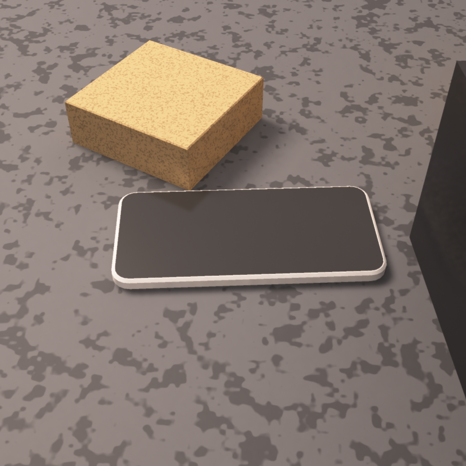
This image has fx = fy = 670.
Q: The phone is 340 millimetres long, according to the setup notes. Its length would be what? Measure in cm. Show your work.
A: Actual span ~ 34.0 cm (given)
There's nothing to calculate: the length is 34.0 cm.
